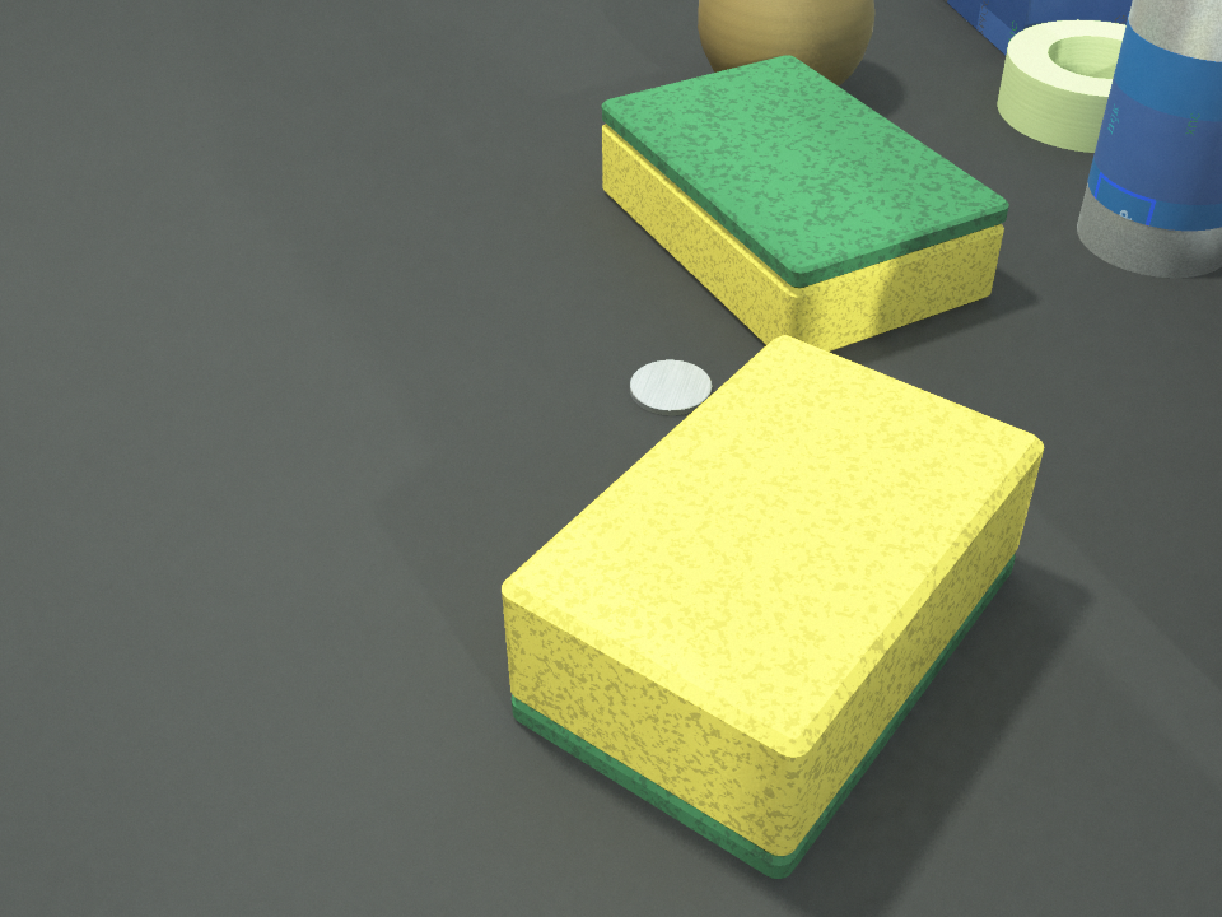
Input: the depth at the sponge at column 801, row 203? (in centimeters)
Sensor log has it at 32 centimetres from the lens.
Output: 32 centimetres
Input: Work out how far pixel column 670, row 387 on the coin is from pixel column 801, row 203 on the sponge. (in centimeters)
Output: 5.5 centimetres
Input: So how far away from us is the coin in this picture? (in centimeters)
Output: 30.8 centimetres
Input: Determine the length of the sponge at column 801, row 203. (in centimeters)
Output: 10.3 centimetres
